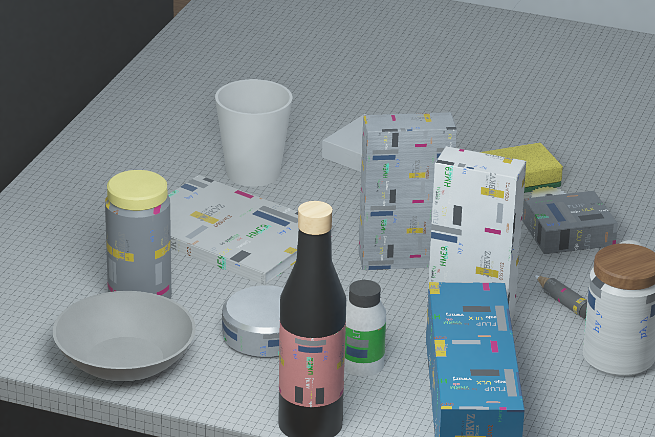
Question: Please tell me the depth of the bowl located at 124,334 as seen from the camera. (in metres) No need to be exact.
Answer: ~2.2 metres

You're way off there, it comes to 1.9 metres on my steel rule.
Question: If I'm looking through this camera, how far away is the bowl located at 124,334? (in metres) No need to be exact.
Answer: 1.9 metres

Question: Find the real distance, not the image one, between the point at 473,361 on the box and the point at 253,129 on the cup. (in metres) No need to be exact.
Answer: ~0.4 metres

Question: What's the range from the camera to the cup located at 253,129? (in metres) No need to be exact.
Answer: ~2.1 metres

